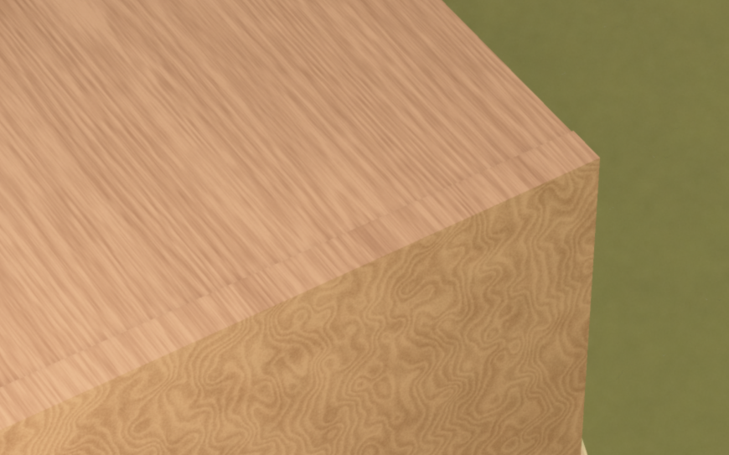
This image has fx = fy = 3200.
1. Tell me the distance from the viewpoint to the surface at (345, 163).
1198 millimeters.
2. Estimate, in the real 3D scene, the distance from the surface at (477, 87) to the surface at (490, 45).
2090 millimeters.
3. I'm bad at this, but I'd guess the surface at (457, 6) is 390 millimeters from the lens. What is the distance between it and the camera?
3356 millimeters.
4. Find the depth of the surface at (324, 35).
1249 millimeters.
